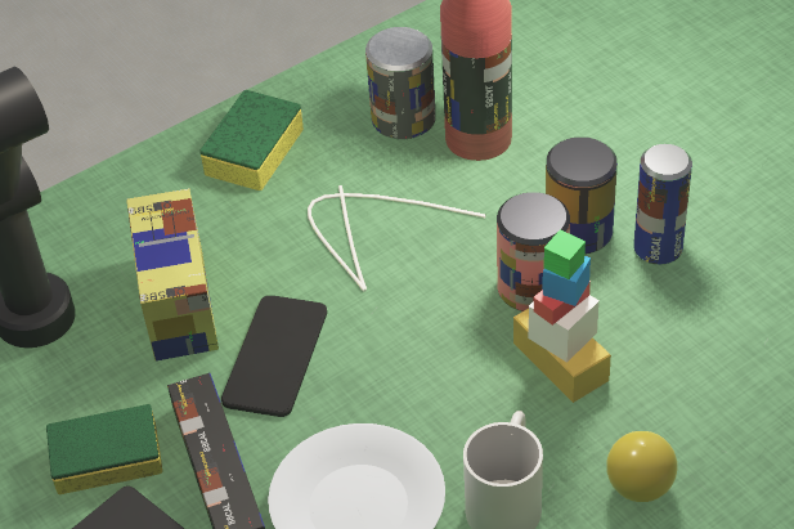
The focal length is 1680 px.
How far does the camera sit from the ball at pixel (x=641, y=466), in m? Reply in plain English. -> 1.55 meters from the camera.
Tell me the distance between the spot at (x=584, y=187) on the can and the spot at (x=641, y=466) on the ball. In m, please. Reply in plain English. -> roughly 0.32 meters
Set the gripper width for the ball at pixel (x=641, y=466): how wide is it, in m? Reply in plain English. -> About 0.06 meters across.
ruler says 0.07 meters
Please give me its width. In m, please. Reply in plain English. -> No need to estimate: it's 0.07 meters.
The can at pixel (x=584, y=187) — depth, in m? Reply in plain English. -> Depth: 1.88 meters.
